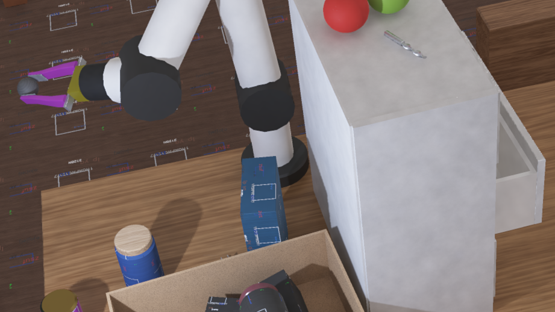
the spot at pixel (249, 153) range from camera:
2.21 m.
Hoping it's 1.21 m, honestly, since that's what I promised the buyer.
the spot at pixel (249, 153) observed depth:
2.21 m.
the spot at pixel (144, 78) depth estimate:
1.8 m.
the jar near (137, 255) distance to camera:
1.92 m.
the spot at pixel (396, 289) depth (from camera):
1.79 m.
